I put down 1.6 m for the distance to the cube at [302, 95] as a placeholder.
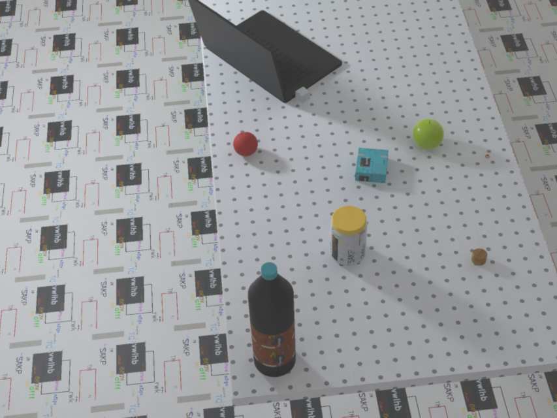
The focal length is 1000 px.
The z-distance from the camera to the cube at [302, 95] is 2.55 m.
